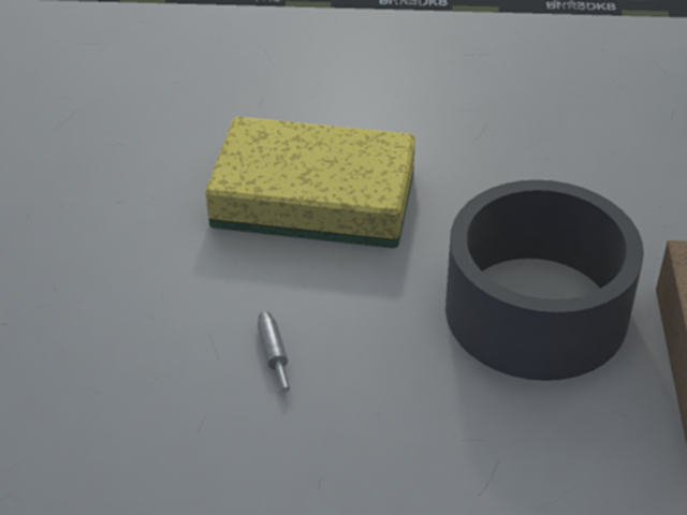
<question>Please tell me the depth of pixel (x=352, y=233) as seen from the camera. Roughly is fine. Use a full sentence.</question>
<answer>Pixel (x=352, y=233) has a depth from the camera of 65 centimeters.</answer>
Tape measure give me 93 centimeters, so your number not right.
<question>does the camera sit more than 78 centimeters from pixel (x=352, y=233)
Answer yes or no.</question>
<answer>yes</answer>
